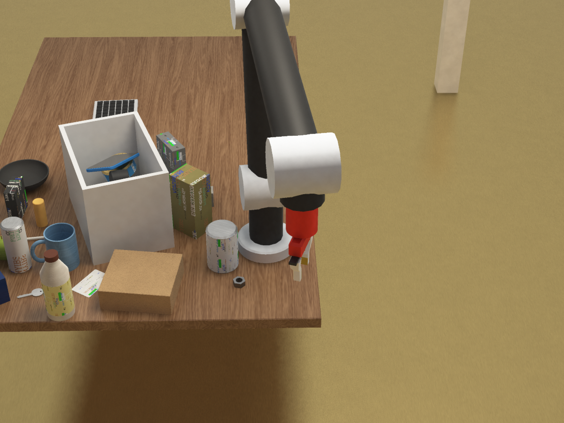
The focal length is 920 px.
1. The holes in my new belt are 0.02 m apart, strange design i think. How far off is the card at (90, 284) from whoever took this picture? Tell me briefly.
Somewhere near 2.15 m.
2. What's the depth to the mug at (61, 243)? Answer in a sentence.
The depth is 2.13 m.
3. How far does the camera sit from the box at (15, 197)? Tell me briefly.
About 2.29 m.
